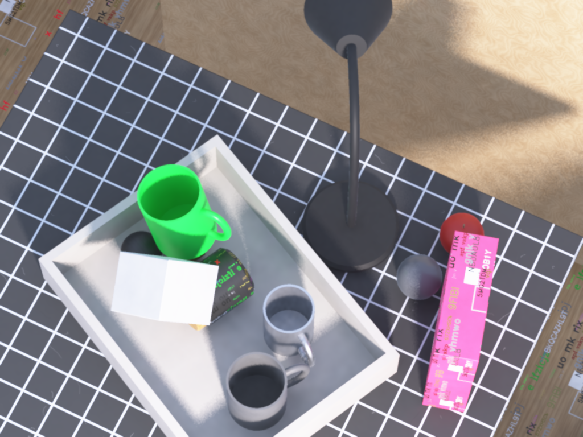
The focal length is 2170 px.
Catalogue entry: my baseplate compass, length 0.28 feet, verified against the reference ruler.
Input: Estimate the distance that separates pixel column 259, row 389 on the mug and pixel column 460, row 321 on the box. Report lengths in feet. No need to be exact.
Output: 1
